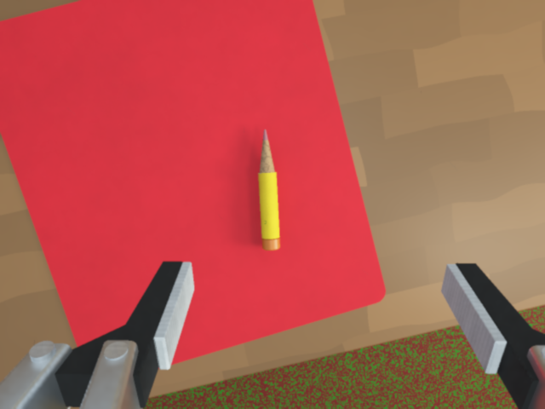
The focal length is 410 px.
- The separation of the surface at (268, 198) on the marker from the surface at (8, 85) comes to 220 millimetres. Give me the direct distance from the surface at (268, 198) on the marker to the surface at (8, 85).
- 220 millimetres
